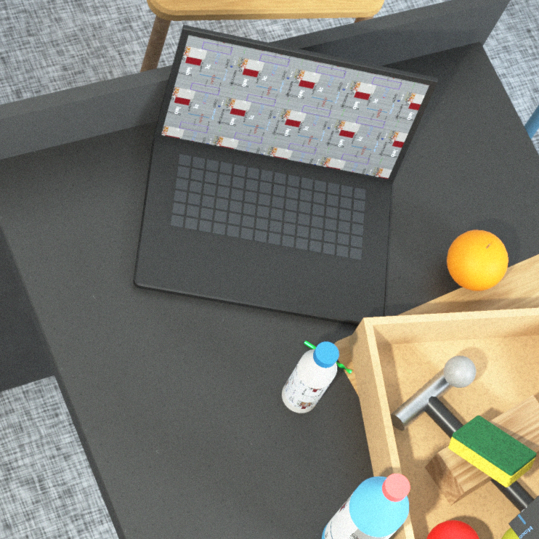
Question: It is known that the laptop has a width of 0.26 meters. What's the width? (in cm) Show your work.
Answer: Actual span = 26.0 cm (your figure)
There's nothing to calculate: the width is 26.0 cm.
